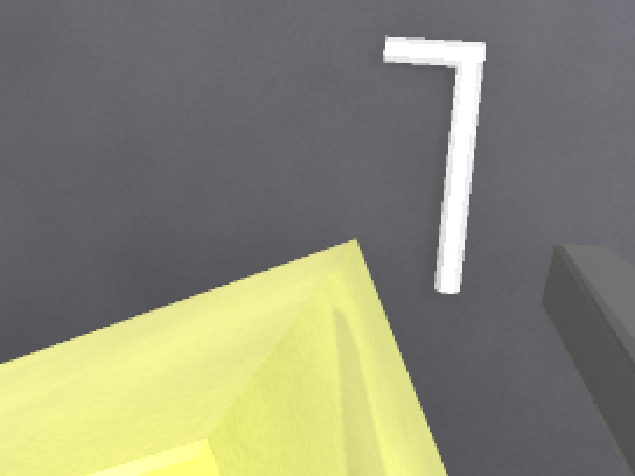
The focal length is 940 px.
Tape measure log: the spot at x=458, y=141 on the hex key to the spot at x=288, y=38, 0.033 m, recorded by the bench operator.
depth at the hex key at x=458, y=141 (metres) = 0.151
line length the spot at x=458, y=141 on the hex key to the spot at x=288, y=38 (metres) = 0.033
